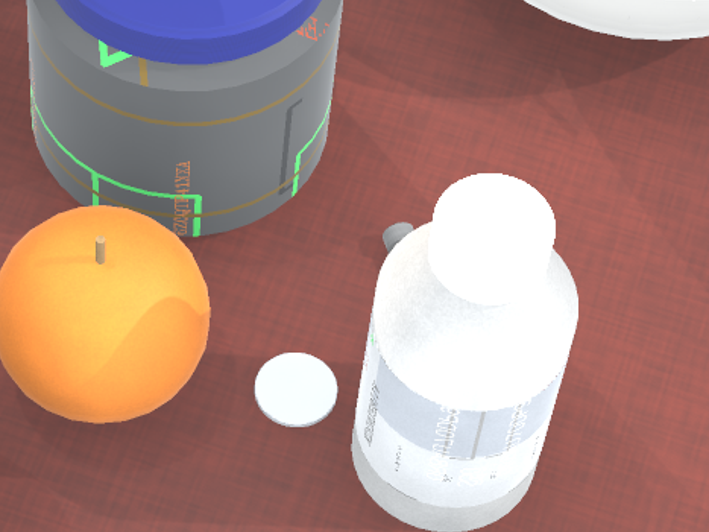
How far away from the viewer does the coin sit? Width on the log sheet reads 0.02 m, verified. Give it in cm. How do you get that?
Actual span = 2.0 cm, as given
Edge pixels: (255, 389), (336, 389)
Span in the image = 336 − 255 = 81 px
Focal length ≈ 2710 px
Distance = focal length × actual span / span in the image = 2710 × 2.0 / 81 = 66.9 cm
